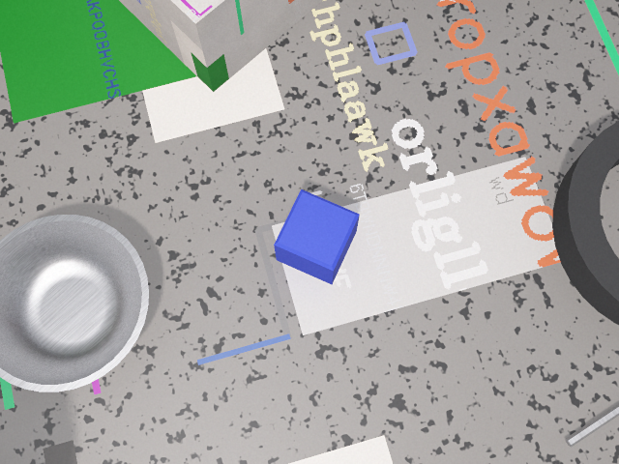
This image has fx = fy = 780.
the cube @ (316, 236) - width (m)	0.03
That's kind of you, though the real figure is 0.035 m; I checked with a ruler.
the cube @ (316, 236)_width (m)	0.035
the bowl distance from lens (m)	0.414
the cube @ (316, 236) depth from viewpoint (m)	0.395
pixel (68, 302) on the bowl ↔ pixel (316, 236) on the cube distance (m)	0.138
